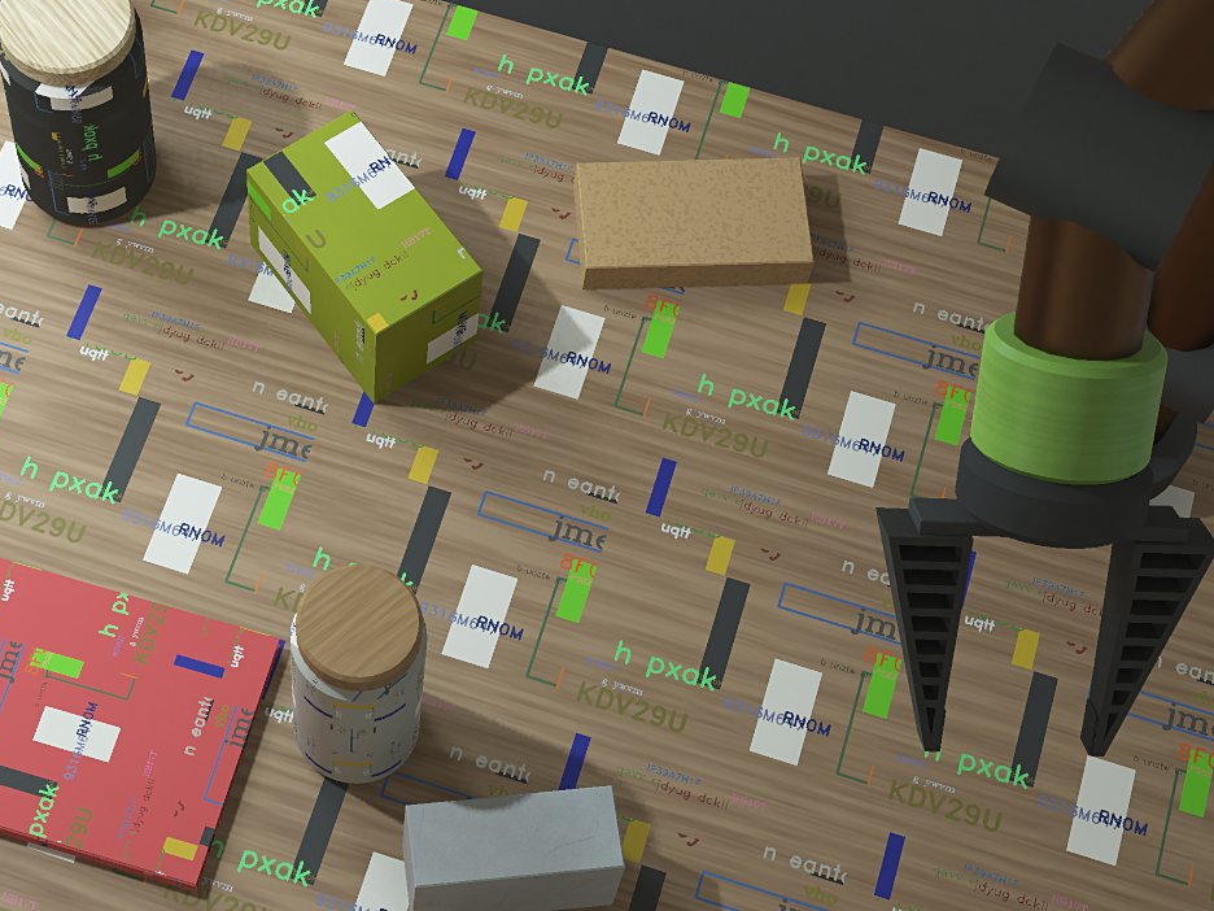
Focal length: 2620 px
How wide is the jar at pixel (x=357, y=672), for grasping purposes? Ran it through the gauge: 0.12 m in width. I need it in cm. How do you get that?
Actual size ≈ 12.0 cm (as stated)
So the width is 12.0 cm.
